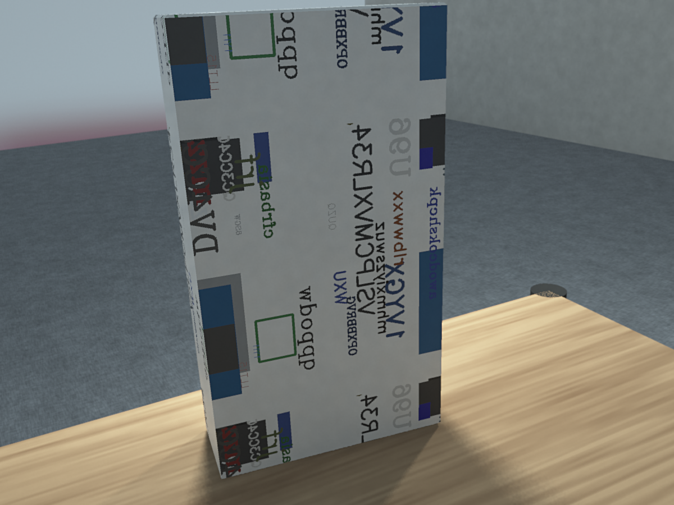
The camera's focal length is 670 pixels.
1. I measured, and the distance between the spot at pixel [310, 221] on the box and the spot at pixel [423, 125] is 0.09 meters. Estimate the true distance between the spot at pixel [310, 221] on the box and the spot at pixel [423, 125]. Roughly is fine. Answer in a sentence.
The Euclidean distance from the spot at pixel [310, 221] on the box to the spot at pixel [423, 125] measures 0.09 meters.
